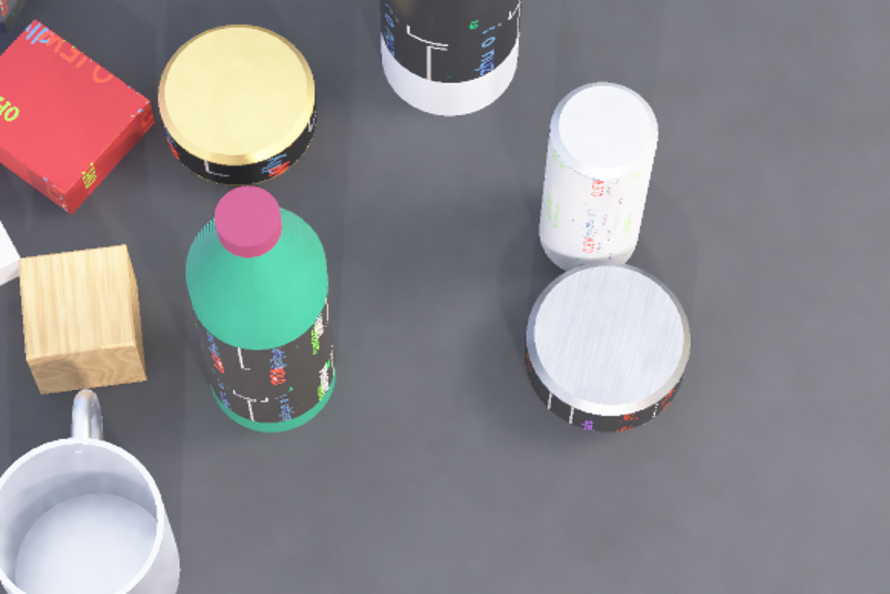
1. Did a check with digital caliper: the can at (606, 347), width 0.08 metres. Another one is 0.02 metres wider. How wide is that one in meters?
0.1 metres
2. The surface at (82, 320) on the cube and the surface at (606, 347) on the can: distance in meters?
0.25 metres
